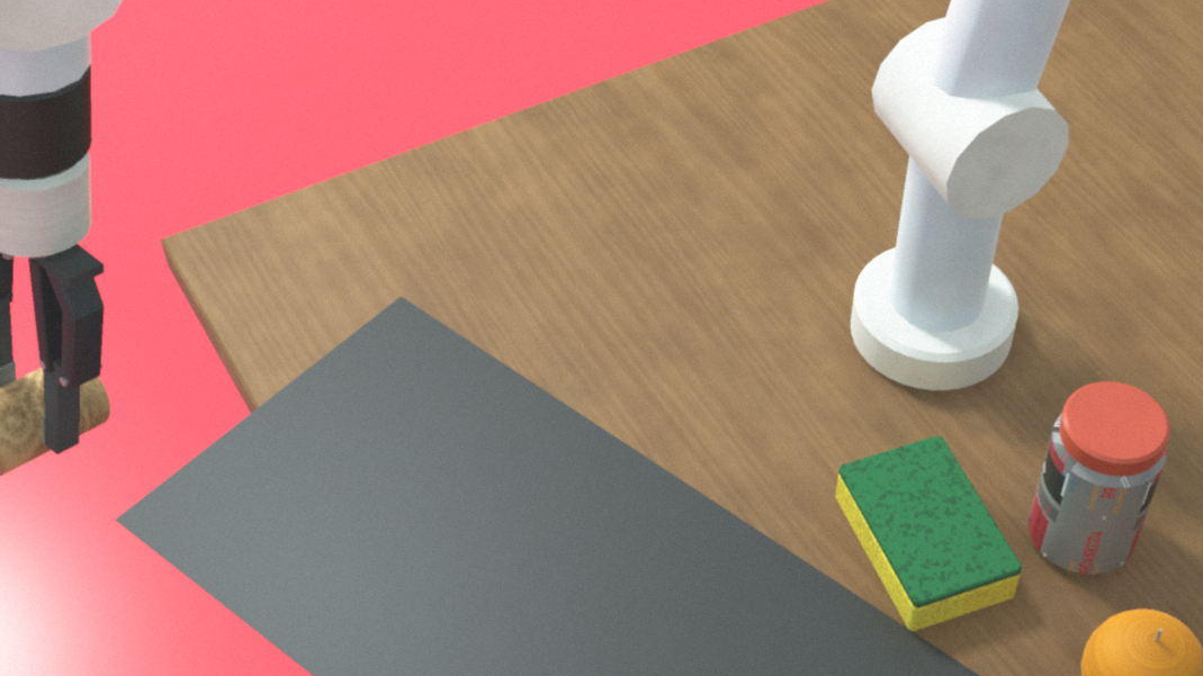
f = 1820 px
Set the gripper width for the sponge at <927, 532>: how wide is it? For the sponge at <927, 532>, the width is 74 mm.
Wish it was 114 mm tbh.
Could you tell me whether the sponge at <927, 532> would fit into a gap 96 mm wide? yes
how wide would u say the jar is In reality, the jar is 62 mm wide.
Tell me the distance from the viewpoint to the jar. In camera coordinates, the jar has a depth of 1000 mm.
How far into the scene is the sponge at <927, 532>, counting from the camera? Seen from the camera, the sponge at <927, 532> lies at a depth of 1048 mm.
